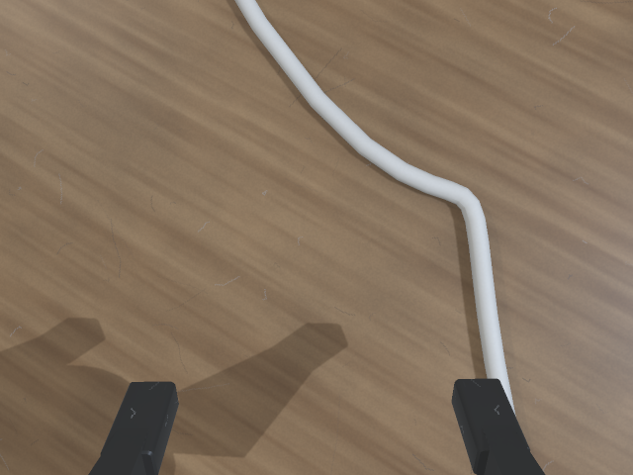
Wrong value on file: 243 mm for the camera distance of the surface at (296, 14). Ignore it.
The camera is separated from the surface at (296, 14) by 194 mm.
